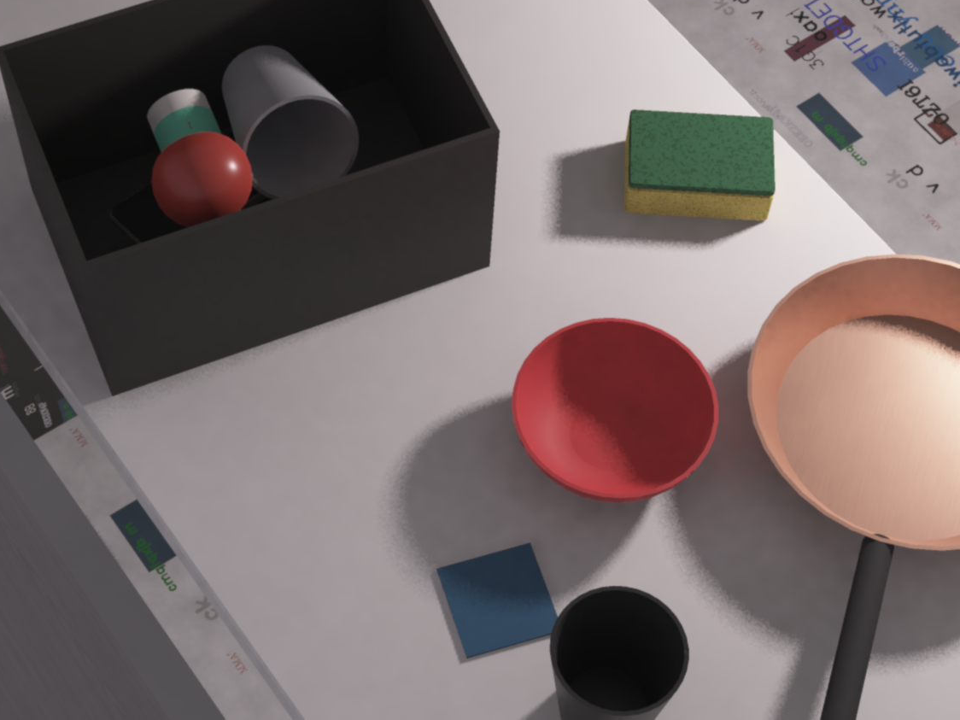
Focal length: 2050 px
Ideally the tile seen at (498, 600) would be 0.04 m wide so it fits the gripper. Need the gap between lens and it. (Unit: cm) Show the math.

Actual size ≈ 6.8 cm
Endpoints: (452, 613), (546, 586)
Apparent size = √((546 − 452)² + (613 − 586)²) = 98 px
Depth = focal length × actual size / apparent size = 2050 × 6.8 / 98 = 142.2 cm
